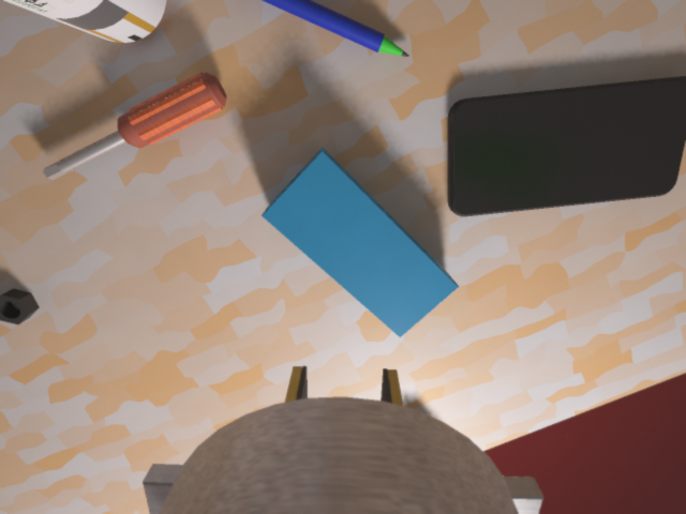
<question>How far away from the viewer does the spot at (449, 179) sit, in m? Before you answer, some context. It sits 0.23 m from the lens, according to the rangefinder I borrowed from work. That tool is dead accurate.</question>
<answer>0.23 m</answer>
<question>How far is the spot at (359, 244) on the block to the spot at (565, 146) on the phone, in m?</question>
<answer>About 0.139 m</answer>
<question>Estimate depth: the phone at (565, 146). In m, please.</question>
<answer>About 0.224 m</answer>
